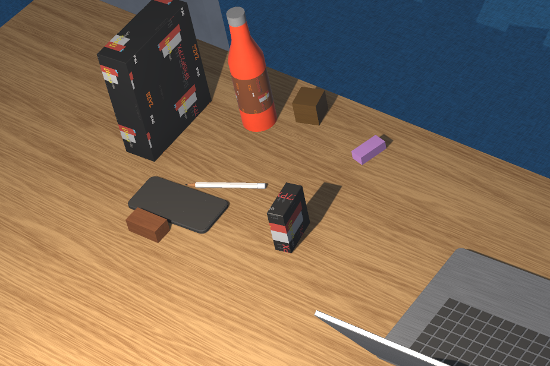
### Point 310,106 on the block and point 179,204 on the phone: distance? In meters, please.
roughly 0.28 m

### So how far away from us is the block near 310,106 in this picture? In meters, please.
roughly 2.87 m

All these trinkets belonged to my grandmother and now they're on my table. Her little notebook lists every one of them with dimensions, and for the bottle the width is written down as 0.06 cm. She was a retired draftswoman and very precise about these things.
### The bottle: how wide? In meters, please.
I think there's been a mix-up: it looks like 0.06 m, not 0.06 cm.

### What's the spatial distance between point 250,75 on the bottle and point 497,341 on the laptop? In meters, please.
roughly 0.65 m

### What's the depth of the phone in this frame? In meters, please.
roughly 2.81 m

